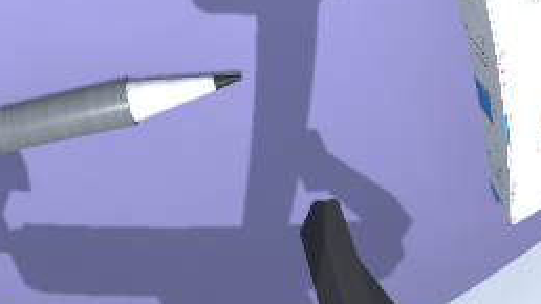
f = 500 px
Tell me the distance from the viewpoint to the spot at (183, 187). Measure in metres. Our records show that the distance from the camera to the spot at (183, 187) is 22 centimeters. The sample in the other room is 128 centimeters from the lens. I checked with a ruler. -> 0.22 m
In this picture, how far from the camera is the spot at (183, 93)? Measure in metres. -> 0.167 m
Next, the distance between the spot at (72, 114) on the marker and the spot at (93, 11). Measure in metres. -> 0.036 m
